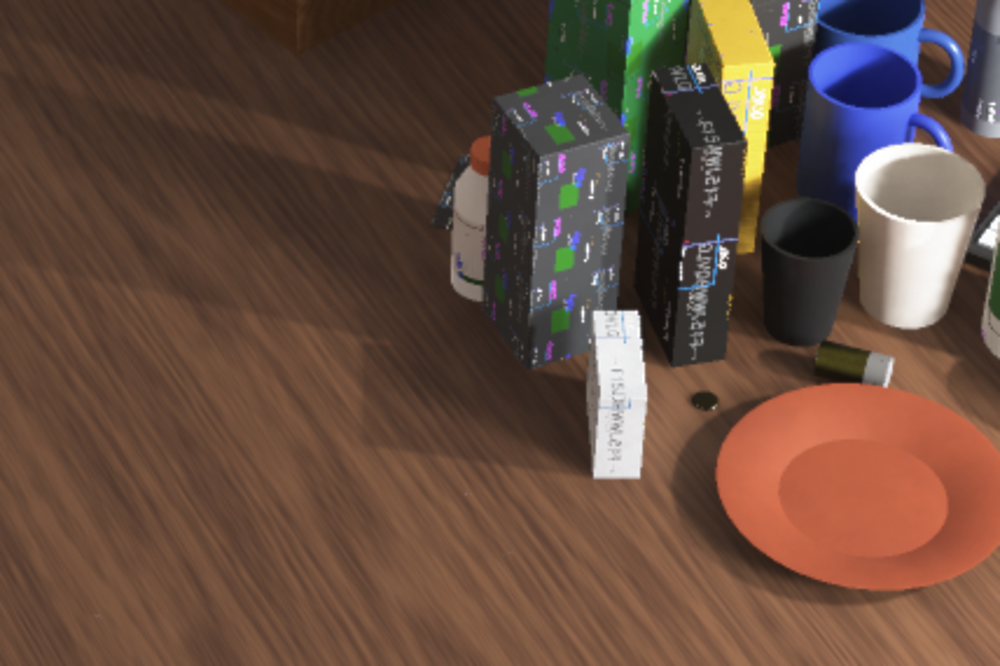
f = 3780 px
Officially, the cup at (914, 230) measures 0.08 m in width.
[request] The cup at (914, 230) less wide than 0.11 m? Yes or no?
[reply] yes
